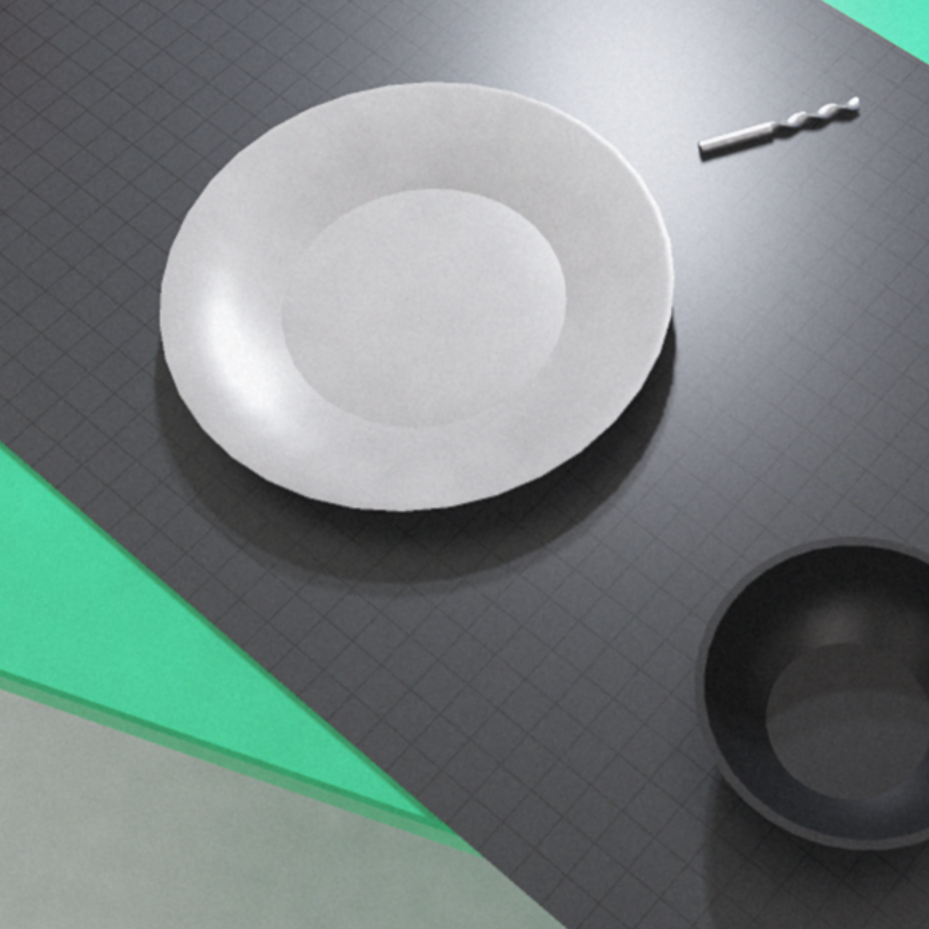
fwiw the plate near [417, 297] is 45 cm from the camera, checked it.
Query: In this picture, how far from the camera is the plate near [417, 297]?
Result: The depth is 45 cm.
